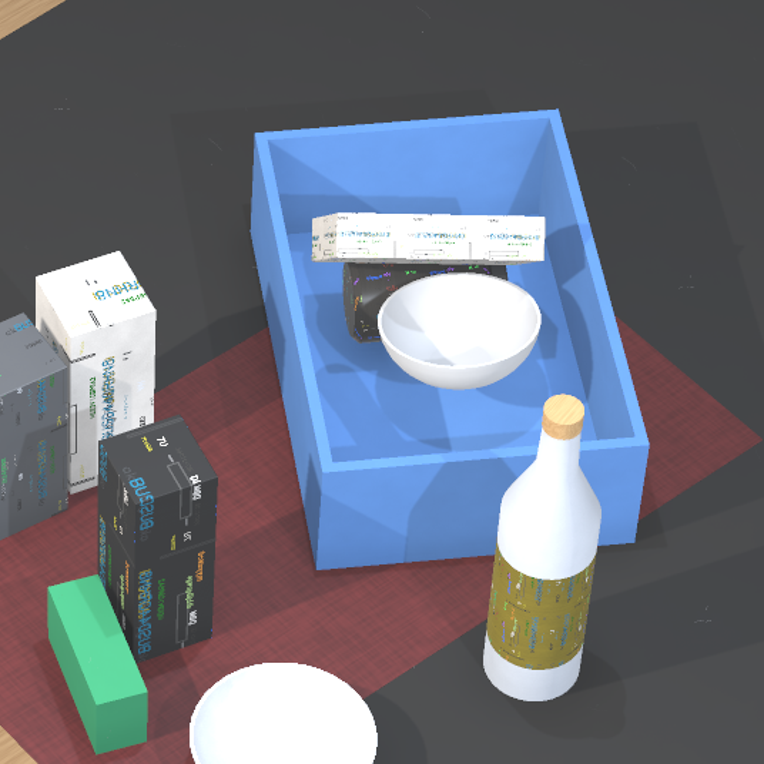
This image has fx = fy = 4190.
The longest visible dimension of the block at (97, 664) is 0.14 meters.
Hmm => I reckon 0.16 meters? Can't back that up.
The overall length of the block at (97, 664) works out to 0.14 meters.
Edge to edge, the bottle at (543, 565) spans 0.07 meters.
